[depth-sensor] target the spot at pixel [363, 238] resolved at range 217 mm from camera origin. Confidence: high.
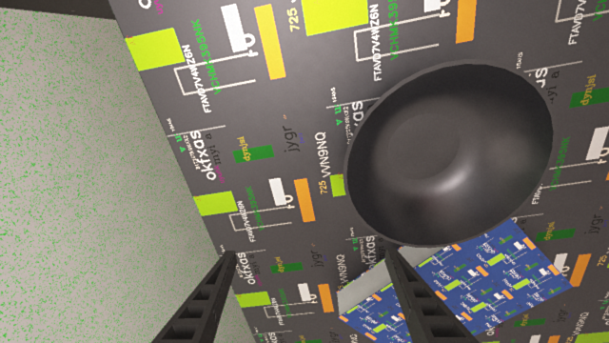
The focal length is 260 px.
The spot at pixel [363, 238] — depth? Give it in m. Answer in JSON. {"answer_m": 0.217}
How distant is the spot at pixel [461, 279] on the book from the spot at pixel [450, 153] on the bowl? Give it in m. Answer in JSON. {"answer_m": 0.098}
